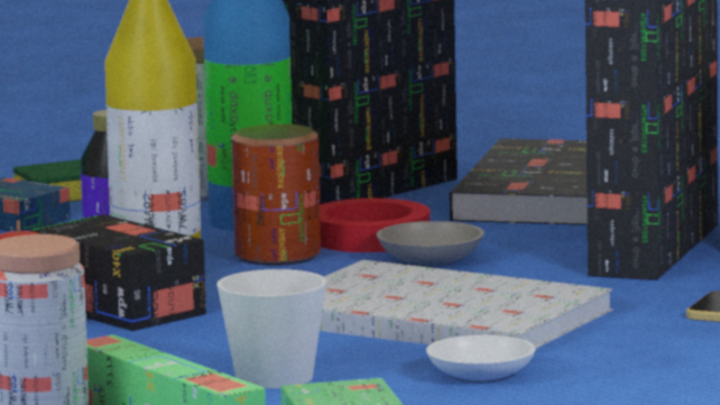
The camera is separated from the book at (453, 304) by 338 centimeters.
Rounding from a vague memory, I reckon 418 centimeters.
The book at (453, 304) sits 338 centimeters from the camera.
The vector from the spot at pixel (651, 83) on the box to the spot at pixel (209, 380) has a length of 59 centimeters.
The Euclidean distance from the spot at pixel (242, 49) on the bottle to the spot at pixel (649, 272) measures 43 centimeters.
